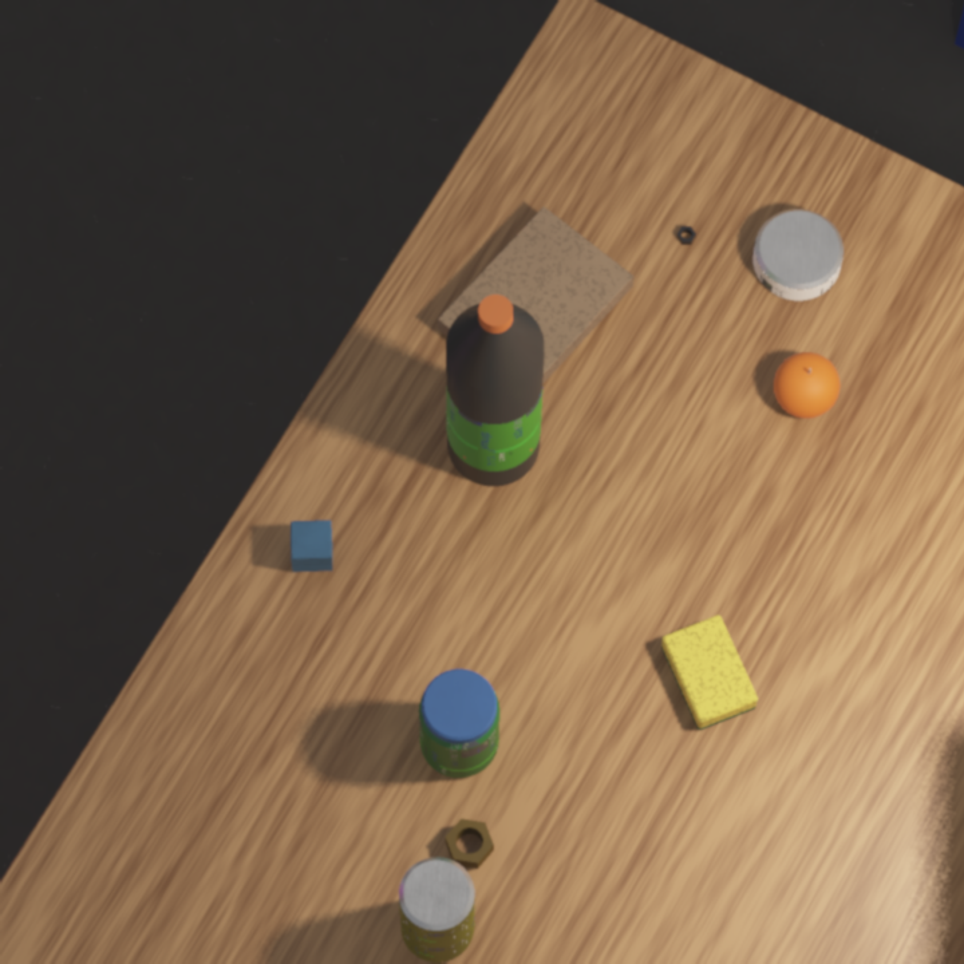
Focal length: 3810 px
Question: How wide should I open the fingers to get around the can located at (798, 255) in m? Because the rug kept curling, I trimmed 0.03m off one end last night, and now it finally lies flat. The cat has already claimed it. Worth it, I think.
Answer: 0.08

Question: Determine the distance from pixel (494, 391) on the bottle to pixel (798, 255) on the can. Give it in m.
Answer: 0.42

